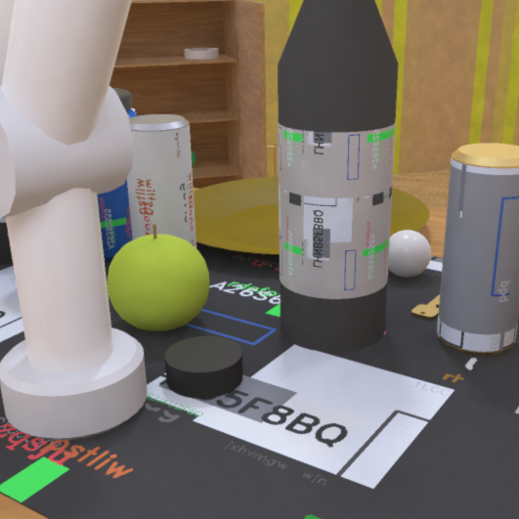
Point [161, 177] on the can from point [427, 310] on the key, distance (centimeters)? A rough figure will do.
Approx. 23 cm.
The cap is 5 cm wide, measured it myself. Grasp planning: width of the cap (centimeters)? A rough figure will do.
5 cm.
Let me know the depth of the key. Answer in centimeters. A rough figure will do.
Approx. 60 cm.
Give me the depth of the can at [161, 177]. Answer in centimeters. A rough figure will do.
Approx. 62 cm.
